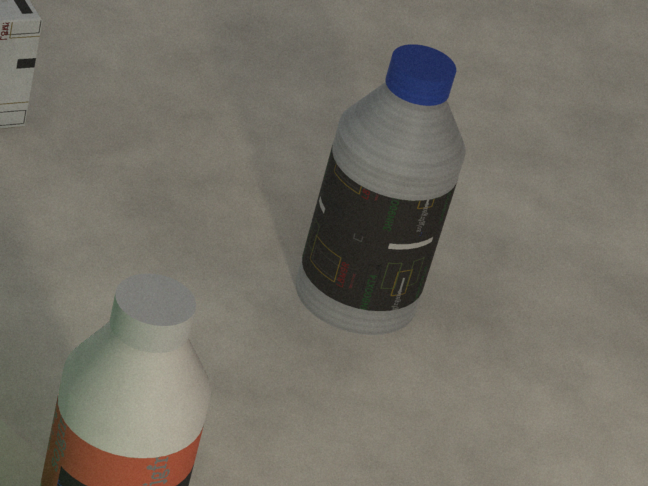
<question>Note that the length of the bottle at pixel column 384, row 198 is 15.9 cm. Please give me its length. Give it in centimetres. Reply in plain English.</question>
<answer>It's 15.9 cm long.</answer>
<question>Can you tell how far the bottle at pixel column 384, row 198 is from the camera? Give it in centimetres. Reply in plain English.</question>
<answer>The camera is 108.8 cm from the bottle at pixel column 384, row 198.</answer>
